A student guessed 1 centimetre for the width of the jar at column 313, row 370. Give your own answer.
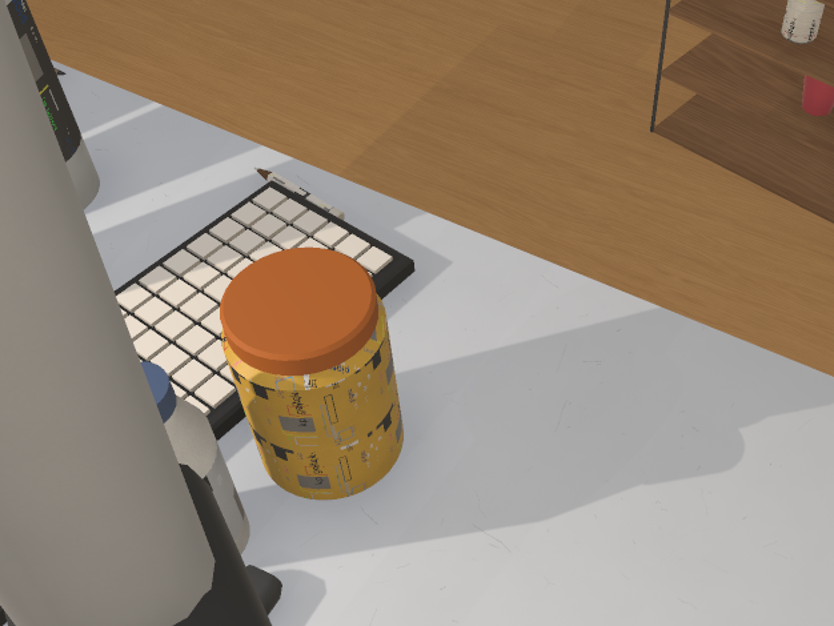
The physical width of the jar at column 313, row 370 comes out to 8 centimetres.
